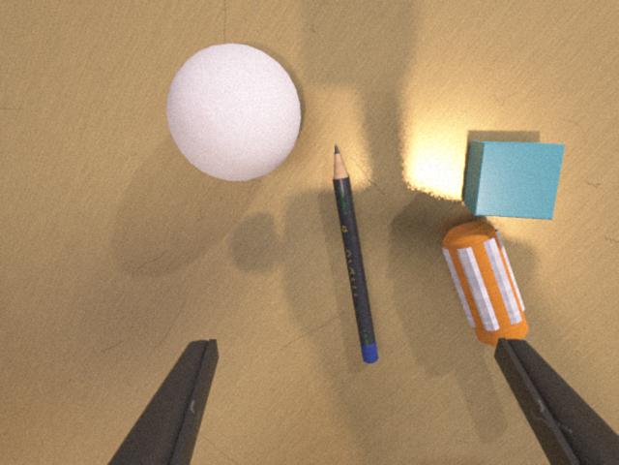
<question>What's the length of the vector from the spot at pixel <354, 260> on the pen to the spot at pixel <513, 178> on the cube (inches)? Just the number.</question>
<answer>2.7</answer>
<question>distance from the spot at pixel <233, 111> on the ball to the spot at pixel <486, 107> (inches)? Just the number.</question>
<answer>3.9</answer>
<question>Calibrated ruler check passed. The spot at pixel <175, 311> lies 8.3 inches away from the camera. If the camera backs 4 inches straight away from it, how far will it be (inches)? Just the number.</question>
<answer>12.3</answer>
